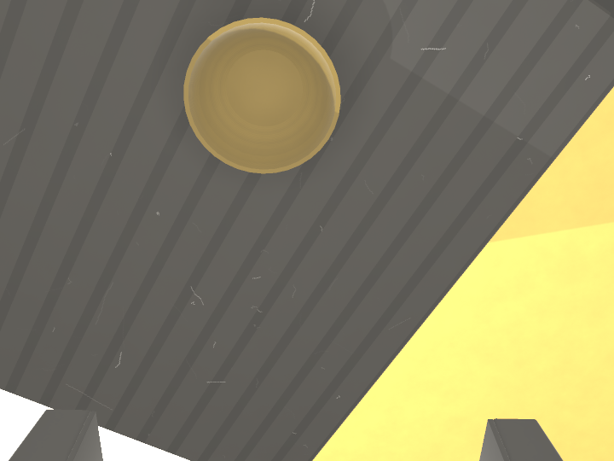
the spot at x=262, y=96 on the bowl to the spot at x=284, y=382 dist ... 26.2 cm
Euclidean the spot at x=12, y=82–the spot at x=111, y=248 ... 14 cm
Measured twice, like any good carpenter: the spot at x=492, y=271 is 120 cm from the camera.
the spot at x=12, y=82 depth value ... 38.7 cm
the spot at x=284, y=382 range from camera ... 50.7 cm
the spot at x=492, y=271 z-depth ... 120 cm
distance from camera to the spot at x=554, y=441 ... 142.1 cm
